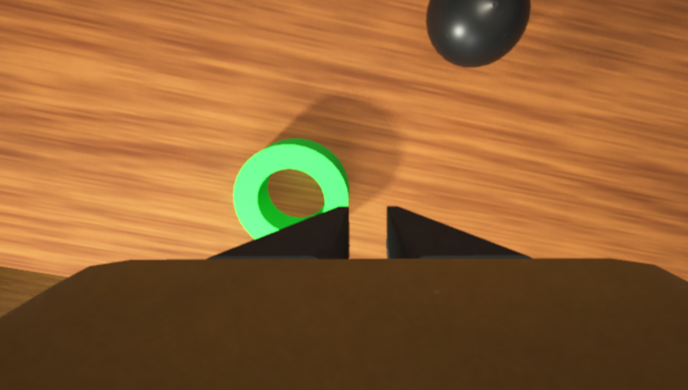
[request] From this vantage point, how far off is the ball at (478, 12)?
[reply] Maybe 11 cm.
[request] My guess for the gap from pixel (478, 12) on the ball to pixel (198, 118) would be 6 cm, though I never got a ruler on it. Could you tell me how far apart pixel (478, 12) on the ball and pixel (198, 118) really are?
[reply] It's about 13 cm.
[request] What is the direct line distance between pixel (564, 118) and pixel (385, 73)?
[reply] ~9 cm
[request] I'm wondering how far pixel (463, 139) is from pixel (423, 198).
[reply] I'd say 4 cm.
